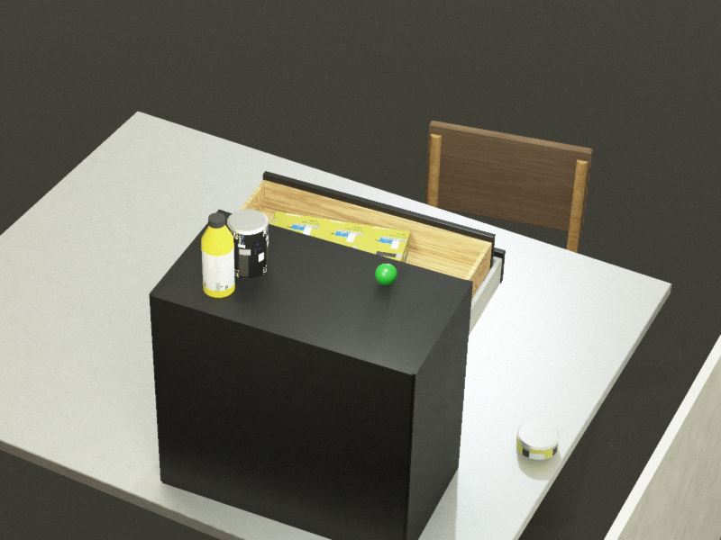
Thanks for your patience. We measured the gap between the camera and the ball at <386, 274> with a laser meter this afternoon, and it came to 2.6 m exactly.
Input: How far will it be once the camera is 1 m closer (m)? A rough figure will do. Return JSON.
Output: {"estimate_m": 1.6}
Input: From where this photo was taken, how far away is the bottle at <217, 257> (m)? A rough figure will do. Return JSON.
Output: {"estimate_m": 2.5}
